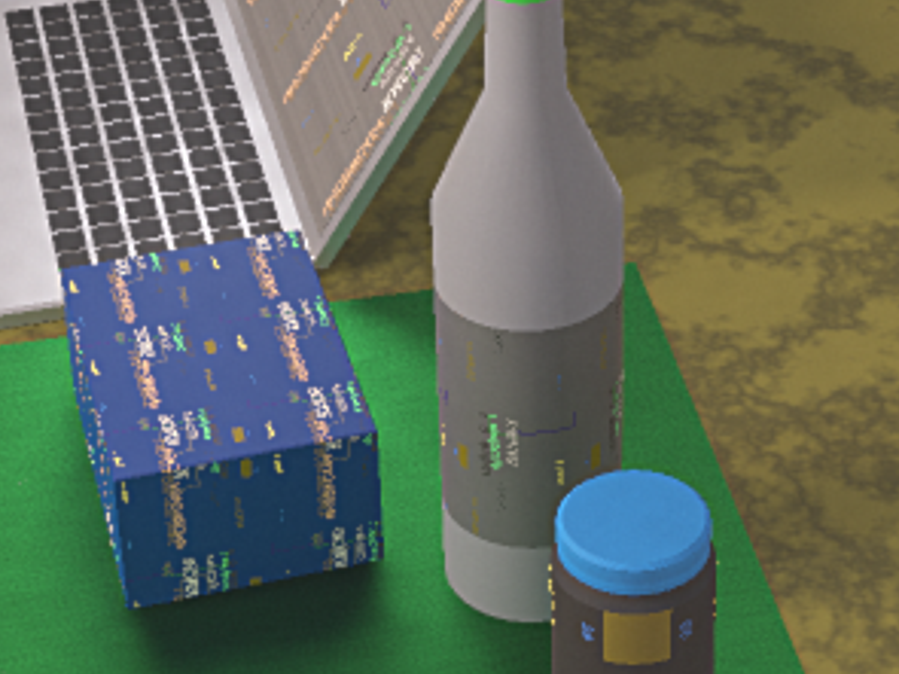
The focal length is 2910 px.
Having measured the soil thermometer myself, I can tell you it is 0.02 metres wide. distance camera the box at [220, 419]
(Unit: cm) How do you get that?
True span ≈ 11.7 cm
Edge pixels: (87, 440), (359, 387)
Span in pixels = √((359 - 87)² + (440 - 387)²) = 277 px
Depth = focal length · true span / span in pixels = 2910 · 11.7 / 277 = 122.9 cm
